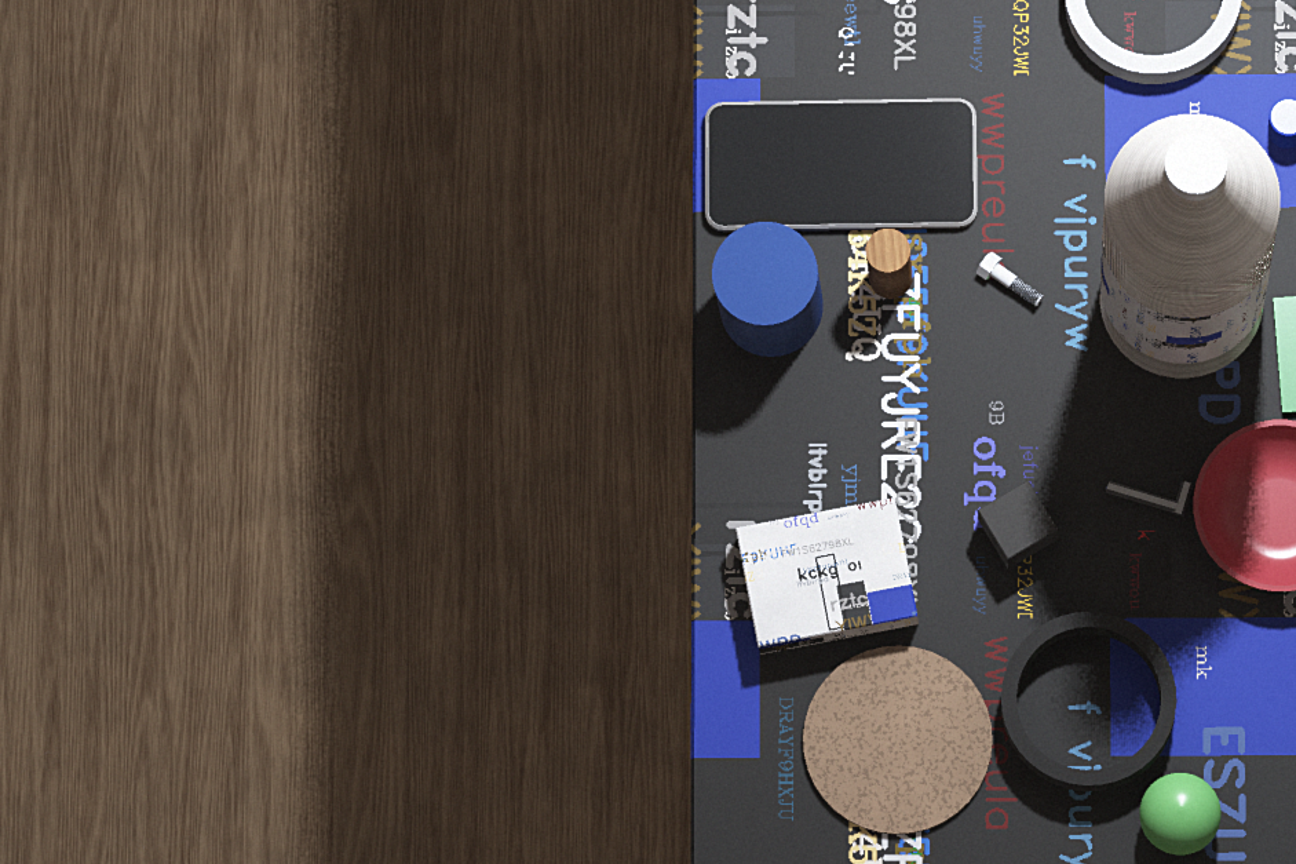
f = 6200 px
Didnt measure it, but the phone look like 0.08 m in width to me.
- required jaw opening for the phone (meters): 0.07
